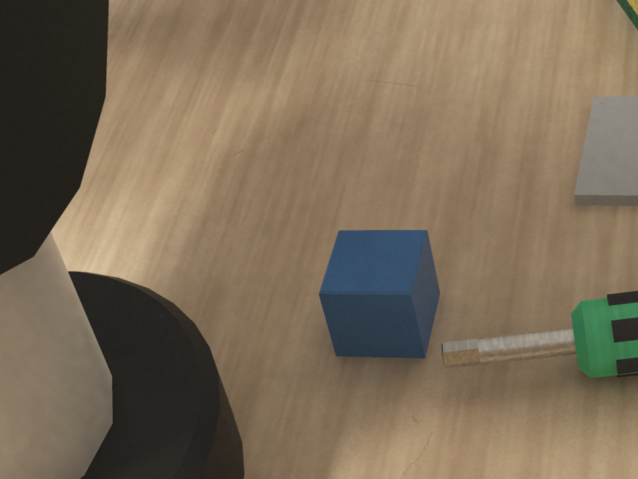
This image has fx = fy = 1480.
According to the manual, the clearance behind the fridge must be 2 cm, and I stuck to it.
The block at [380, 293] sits 41 cm from the camera.
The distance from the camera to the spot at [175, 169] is 51 cm.
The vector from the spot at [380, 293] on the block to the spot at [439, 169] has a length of 9 cm.
